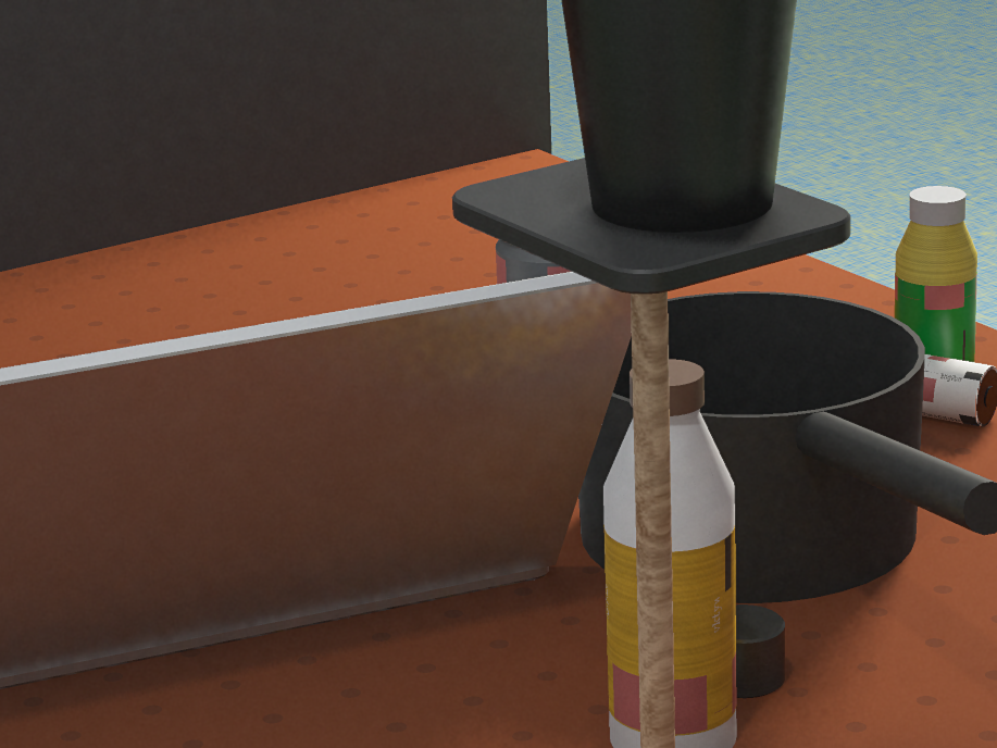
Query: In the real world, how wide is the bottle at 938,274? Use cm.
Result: about 4.4 cm
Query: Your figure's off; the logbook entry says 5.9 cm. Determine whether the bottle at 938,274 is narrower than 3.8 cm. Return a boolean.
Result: false
